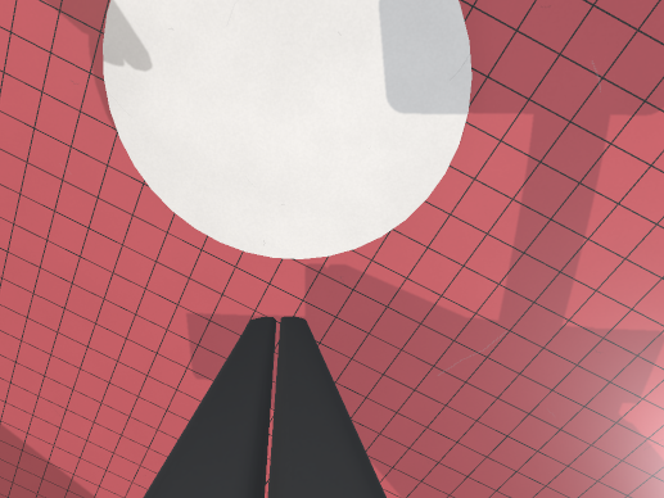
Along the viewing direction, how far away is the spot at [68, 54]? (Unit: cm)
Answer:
Approx. 13.7 cm.
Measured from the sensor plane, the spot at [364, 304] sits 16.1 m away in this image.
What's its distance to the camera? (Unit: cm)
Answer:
16.1 m can't be right. It looks like about 16.1 cm.
